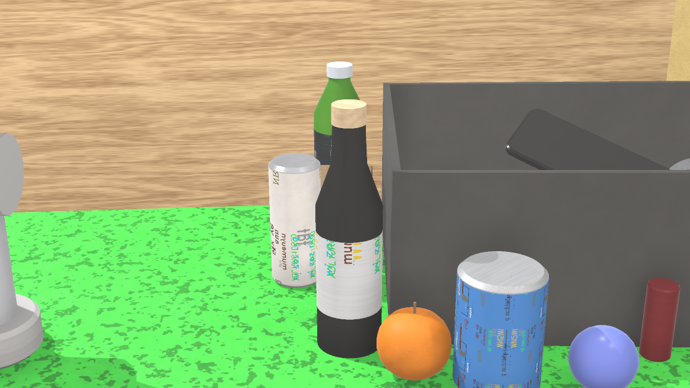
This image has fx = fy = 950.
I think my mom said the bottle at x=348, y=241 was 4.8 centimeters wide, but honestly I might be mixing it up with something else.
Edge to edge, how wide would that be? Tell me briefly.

It measures about 5.9 centimeters.

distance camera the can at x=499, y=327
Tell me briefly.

I'd estimate 76.3 centimeters.

